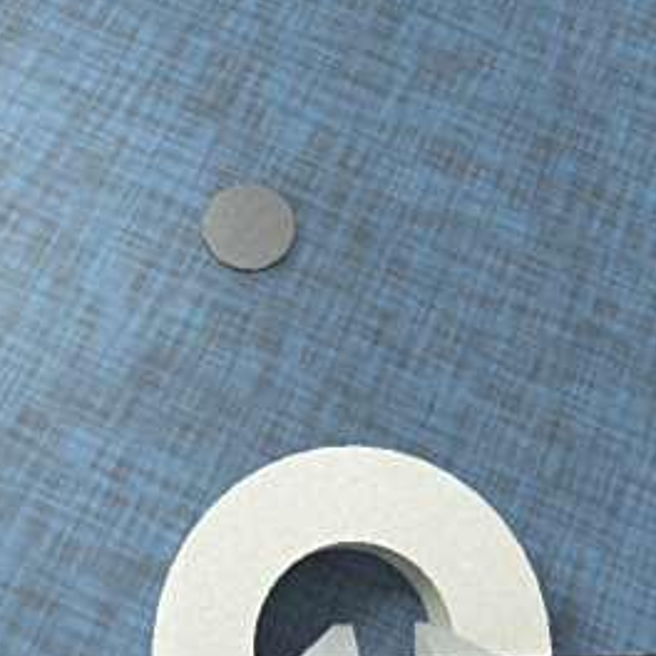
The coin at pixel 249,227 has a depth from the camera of 18.2 cm.
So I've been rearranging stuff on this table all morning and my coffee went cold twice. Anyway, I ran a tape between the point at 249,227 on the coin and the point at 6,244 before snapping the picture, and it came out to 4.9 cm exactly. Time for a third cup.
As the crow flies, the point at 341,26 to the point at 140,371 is 8.9 cm.
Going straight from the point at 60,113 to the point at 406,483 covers 10.6 cm.
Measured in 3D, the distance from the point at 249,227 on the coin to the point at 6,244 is 4.9 cm.
